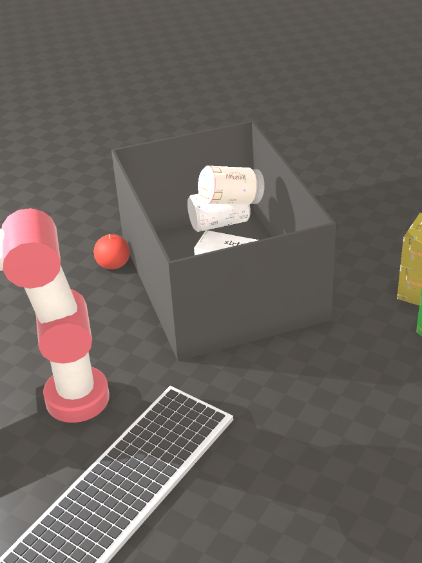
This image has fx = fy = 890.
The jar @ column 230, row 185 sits 5.4 feet from the camera.
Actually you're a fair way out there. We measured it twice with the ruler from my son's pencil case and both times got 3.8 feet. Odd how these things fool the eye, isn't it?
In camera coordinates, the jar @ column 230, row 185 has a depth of 3.8 feet.
